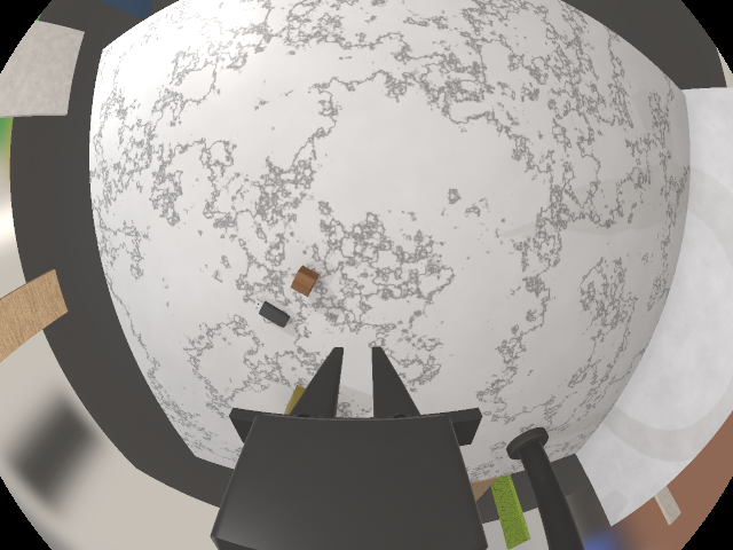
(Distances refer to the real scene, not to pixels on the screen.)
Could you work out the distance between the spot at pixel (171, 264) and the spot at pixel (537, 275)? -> 444 mm
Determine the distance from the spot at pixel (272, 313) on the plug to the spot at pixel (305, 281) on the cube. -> 64 mm
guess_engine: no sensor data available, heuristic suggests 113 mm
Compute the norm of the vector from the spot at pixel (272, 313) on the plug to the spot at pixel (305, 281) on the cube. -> 64 mm
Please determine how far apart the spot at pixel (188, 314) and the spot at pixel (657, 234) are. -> 719 mm
